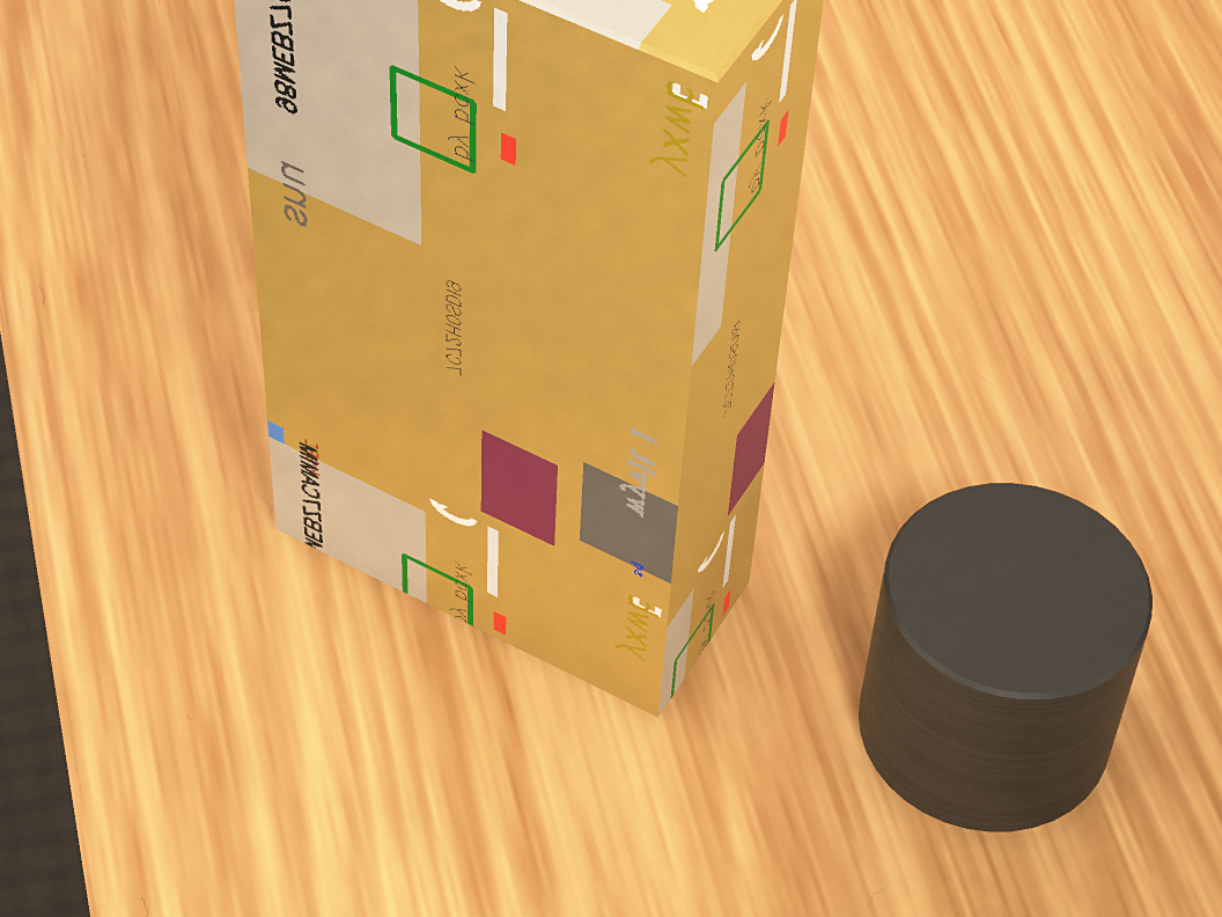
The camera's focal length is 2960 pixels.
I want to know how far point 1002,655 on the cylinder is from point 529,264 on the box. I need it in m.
Approx. 0.11 m
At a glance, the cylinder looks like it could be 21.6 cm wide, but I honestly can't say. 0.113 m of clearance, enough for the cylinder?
Yes
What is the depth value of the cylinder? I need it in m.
Approx. 0.515 m
